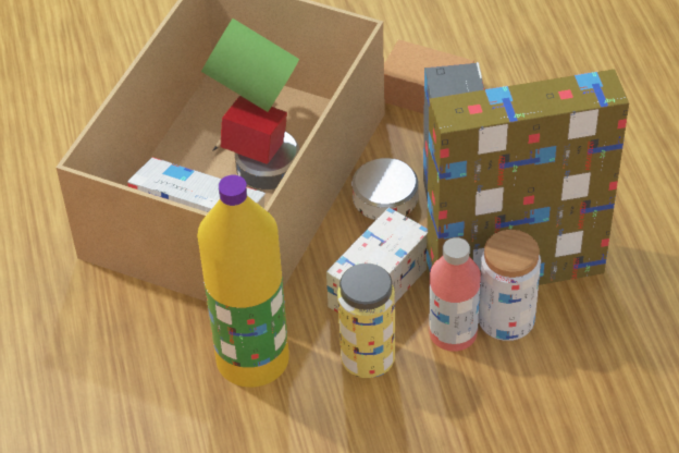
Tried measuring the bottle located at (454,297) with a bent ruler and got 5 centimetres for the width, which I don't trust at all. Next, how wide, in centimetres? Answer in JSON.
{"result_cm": 6}
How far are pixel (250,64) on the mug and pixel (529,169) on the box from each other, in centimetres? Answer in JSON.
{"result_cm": 40}
